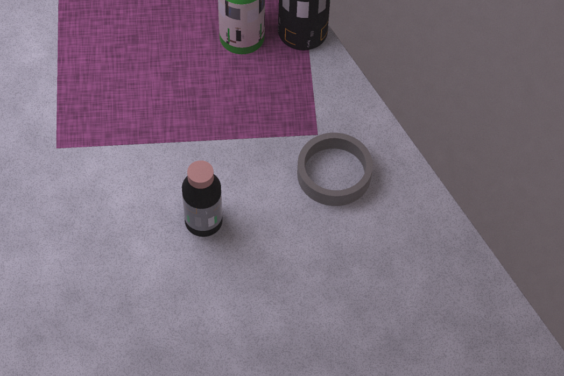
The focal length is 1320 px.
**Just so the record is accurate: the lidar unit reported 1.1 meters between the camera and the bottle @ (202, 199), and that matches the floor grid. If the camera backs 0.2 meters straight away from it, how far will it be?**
1.3 meters

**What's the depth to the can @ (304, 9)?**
1.2 meters

